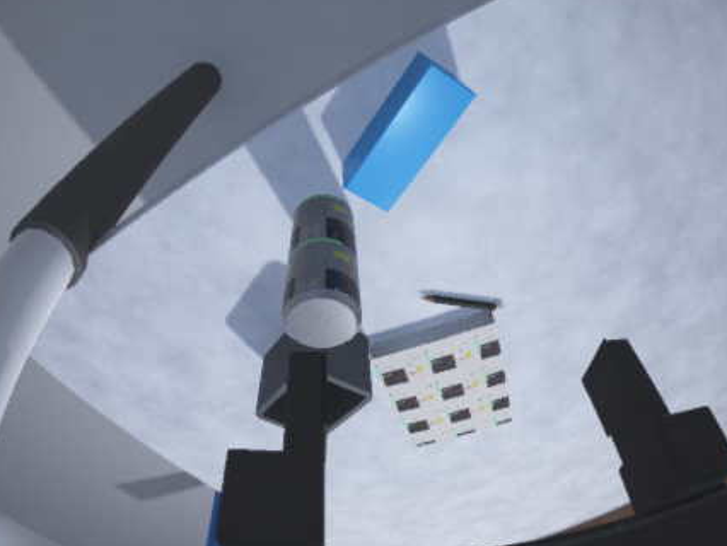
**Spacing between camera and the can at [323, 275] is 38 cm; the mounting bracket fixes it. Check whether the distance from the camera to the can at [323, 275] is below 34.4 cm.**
No.

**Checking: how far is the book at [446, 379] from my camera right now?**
Roughly 67 cm.

